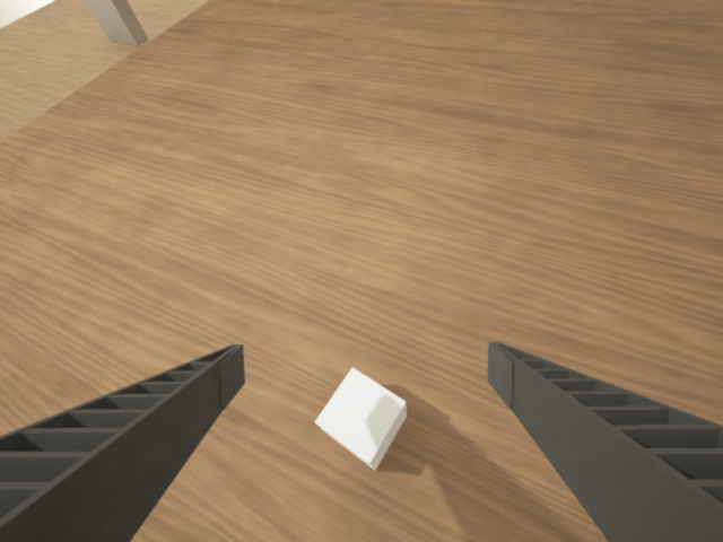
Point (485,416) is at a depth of 21.1cm.
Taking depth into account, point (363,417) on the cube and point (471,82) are 38.1cm apart.
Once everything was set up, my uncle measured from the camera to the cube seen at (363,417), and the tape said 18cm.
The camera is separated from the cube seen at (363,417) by 18cm.
